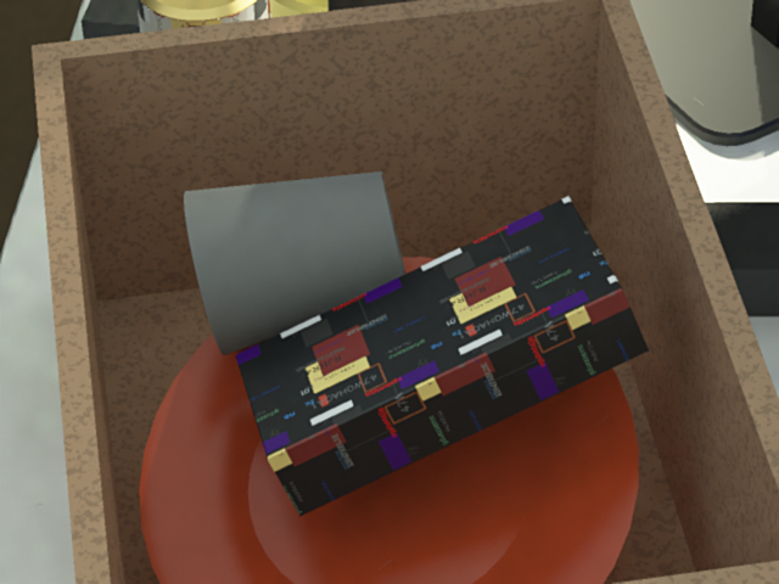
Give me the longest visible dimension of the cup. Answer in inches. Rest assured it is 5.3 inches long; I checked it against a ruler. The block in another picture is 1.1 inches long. 5.3
